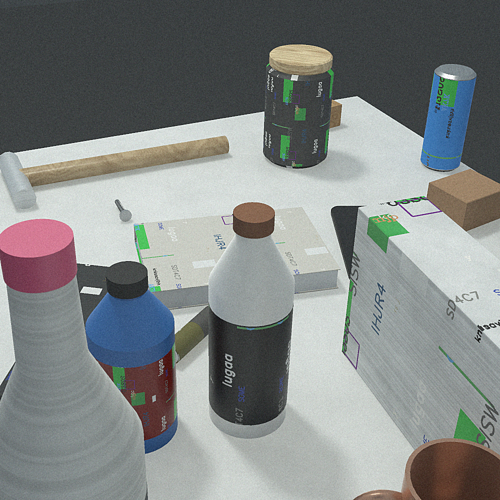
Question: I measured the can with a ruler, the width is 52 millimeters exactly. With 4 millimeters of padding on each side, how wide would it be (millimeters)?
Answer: 60 millimeters

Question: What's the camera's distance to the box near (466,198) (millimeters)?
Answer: about 909 millimeters

